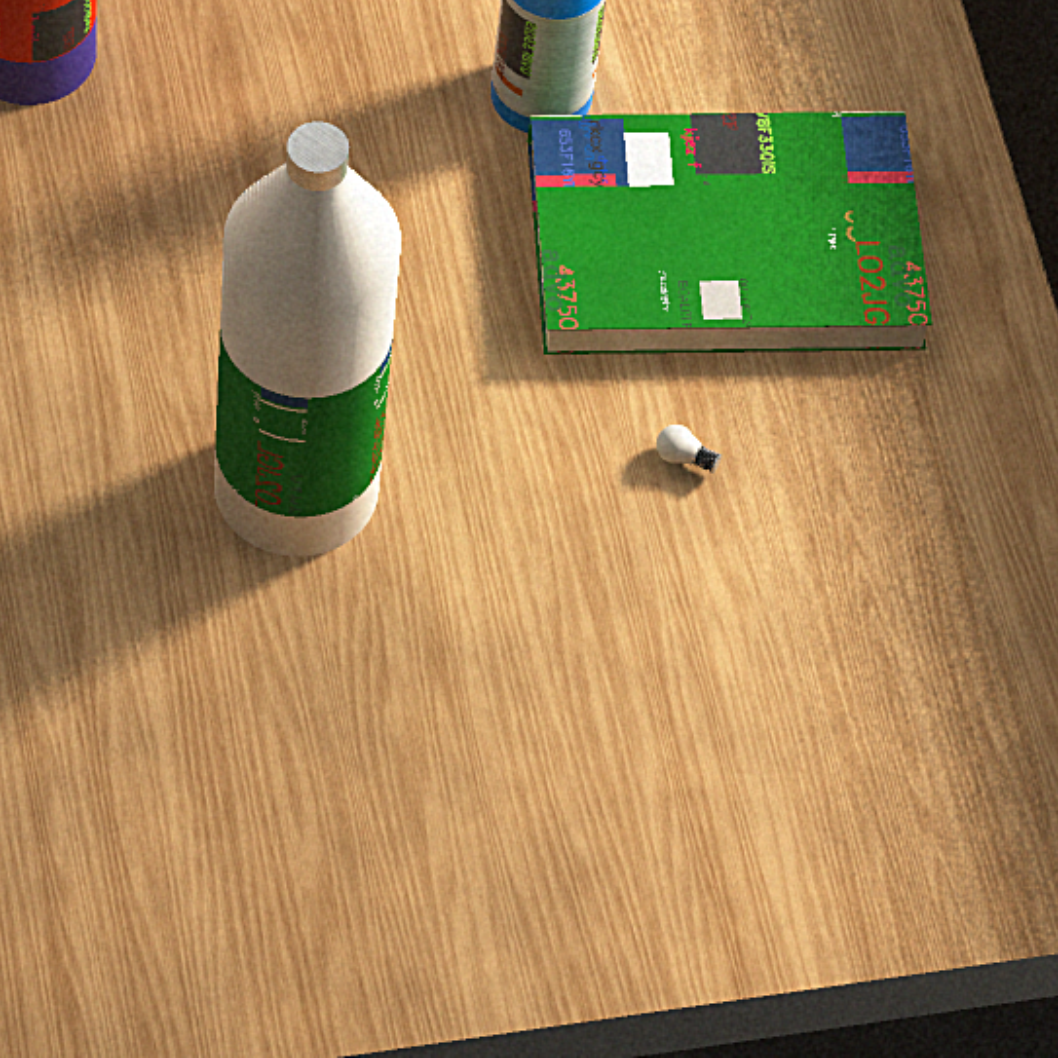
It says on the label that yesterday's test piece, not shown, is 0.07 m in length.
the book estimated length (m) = 0.21
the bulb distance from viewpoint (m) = 2.72
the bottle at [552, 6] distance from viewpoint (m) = 2.76
